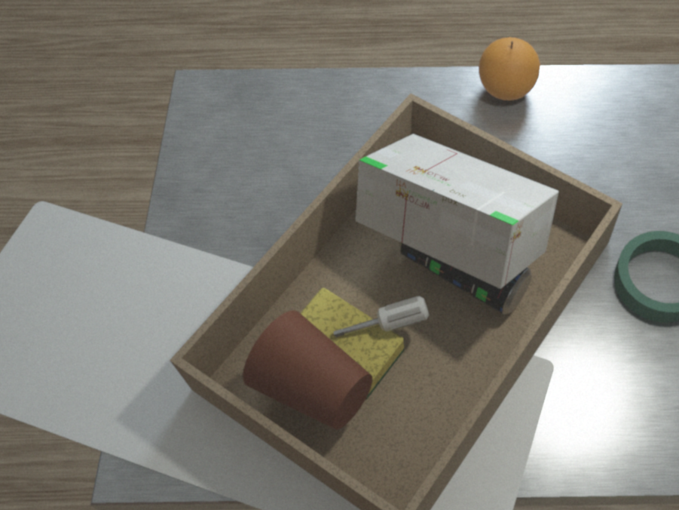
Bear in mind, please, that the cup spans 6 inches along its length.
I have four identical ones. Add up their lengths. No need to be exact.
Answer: 24 inches.
